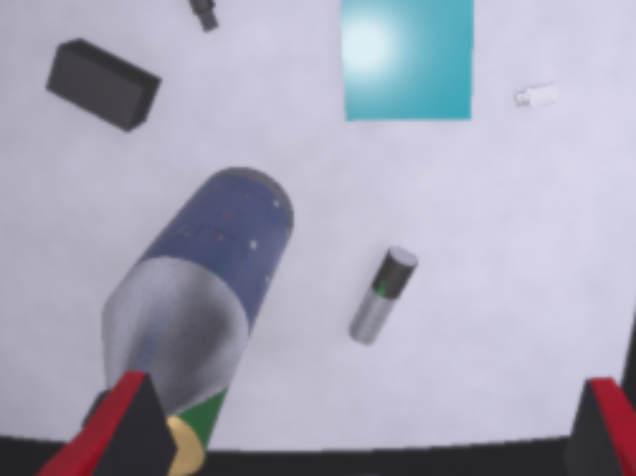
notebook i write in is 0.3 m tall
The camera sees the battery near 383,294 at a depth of 0.335 m.
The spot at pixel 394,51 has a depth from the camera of 0.279 m.
